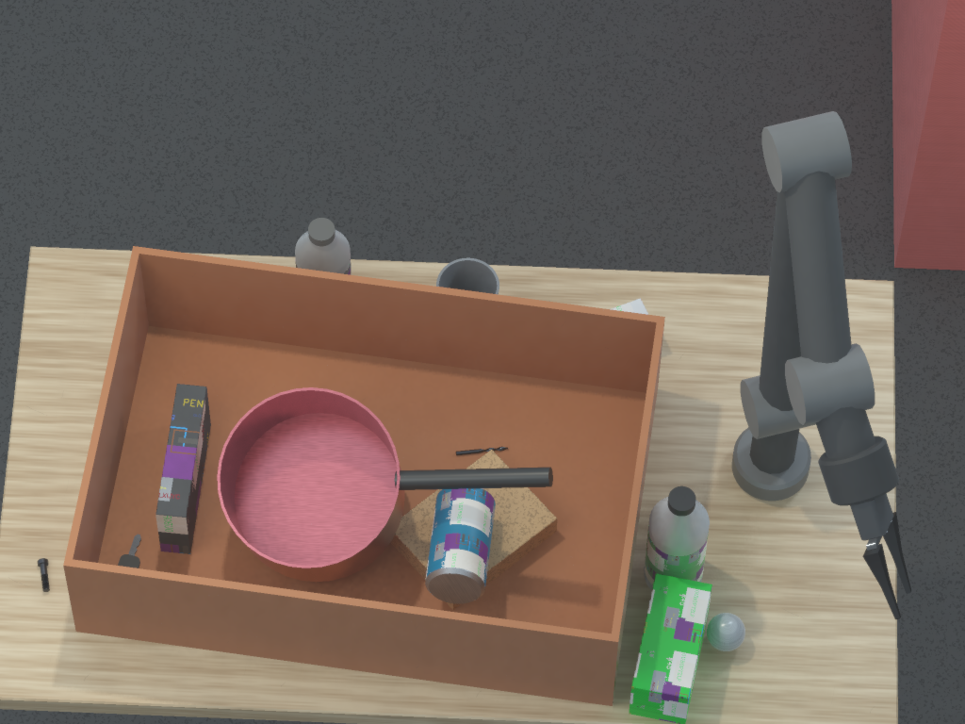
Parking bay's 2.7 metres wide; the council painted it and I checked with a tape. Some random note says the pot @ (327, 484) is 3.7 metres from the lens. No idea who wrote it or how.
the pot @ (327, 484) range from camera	4.5 metres.
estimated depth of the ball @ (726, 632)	4.4 metres.
